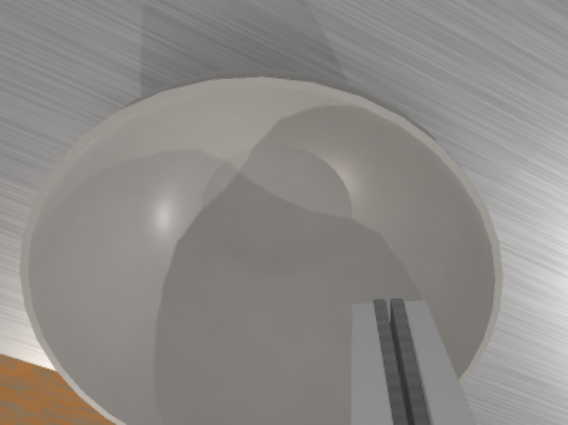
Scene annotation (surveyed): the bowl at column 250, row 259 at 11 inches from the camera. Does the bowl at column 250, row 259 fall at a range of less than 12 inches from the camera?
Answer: yes
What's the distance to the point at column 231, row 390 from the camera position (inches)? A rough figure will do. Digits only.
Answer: 11
